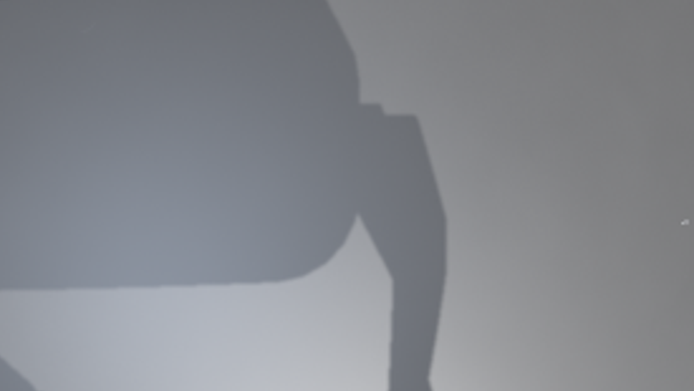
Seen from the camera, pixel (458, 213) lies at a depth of 13.1 cm.
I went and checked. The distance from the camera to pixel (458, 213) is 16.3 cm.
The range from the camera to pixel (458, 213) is 16.3 cm.
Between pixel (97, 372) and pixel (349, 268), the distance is 7.3 cm.
